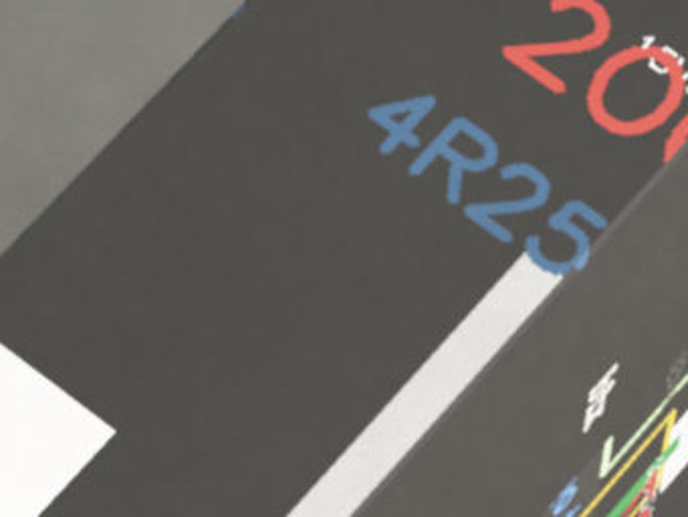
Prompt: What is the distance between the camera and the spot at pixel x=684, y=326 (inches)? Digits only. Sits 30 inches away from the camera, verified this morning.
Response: 30

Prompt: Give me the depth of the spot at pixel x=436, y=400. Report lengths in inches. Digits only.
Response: 26.6

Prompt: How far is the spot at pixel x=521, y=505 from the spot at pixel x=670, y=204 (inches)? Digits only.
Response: 2.4

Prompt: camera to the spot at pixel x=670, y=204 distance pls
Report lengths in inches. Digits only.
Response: 27.8

